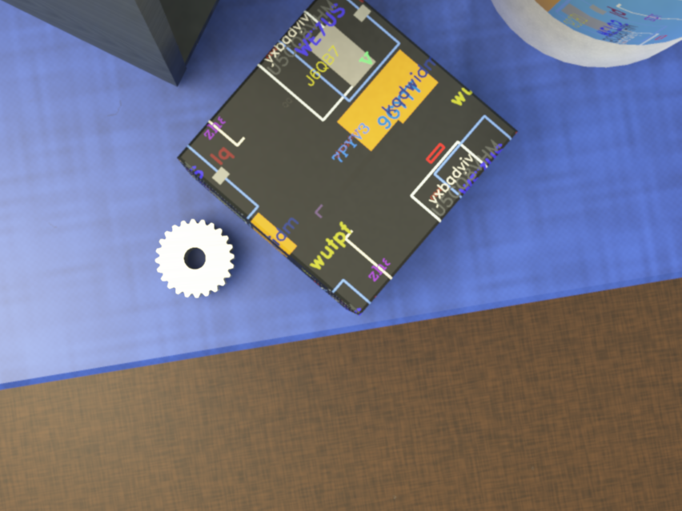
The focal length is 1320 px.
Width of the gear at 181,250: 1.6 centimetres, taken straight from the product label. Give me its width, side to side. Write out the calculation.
Physical size ≈ 1.6 cm (given)
Answer: 1.6 cm
